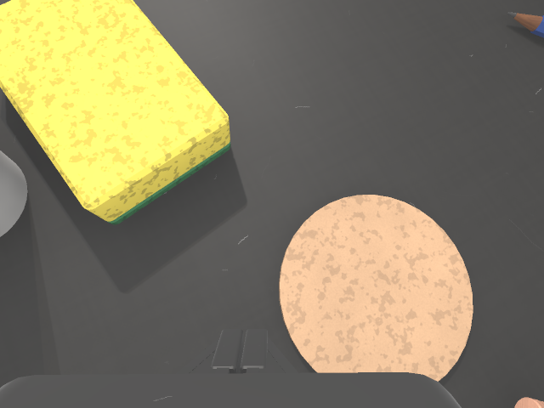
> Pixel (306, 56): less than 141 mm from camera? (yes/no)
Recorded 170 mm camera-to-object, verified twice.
no
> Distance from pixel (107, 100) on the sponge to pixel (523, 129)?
about 193 mm
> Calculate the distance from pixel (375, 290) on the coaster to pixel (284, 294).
about 37 mm
